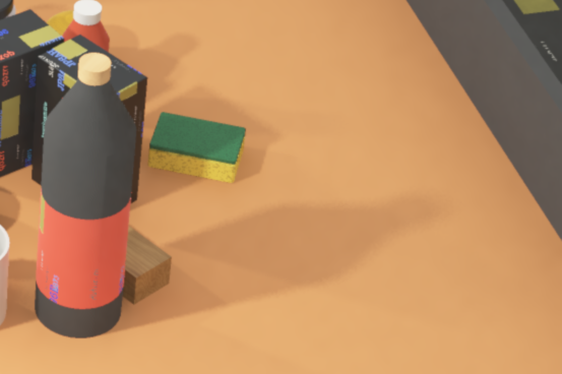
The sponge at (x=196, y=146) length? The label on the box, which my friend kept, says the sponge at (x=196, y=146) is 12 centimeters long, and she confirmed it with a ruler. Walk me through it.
Actual size: about 12.0 cm (your figure)
There's nothing to calculate: the length is 12.0 cm.
